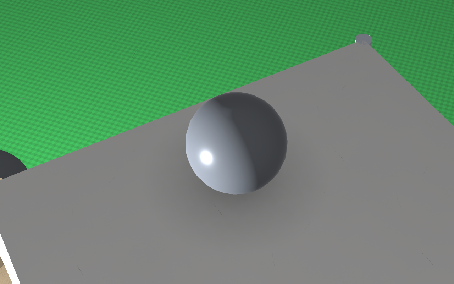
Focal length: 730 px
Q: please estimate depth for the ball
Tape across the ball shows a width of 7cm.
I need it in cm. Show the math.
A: True size = 7.0 cm, as given
Opposite edges: (190, 120), (281, 166)
Size in the image = √((281 − 190)² + (166 − 120)²) = 102 px
Depth = focal length × true size ÷ size in the image = 730 × 7.0 ÷ 102 = 50.1 cm
